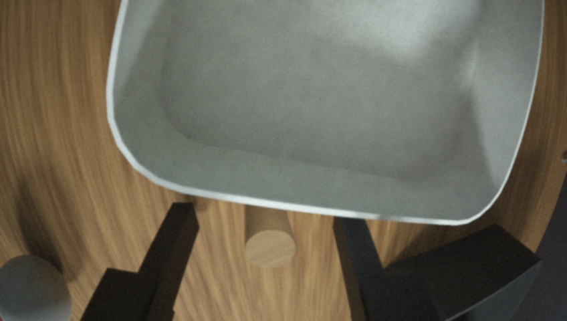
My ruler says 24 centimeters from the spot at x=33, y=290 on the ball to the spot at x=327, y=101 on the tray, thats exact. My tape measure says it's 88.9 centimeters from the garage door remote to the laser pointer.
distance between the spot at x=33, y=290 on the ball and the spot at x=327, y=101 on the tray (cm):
24
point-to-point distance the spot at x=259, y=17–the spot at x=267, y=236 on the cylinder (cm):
10.8
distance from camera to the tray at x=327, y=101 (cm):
13.7
